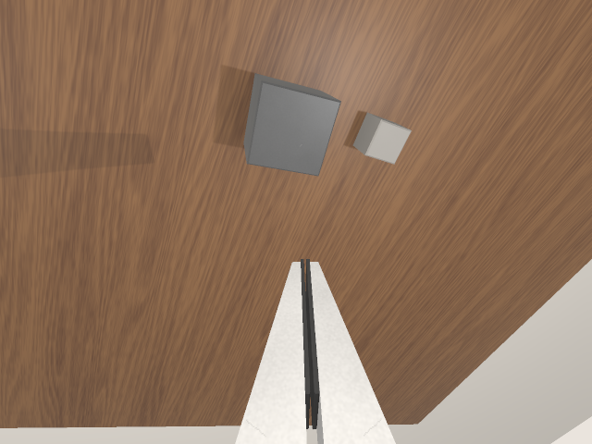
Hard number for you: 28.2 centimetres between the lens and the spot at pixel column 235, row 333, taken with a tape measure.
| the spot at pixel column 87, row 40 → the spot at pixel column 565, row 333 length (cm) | 251.3 |
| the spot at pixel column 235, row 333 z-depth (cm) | 28.2 |
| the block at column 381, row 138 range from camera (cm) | 18.1 |
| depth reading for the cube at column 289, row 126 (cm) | 14.8 |
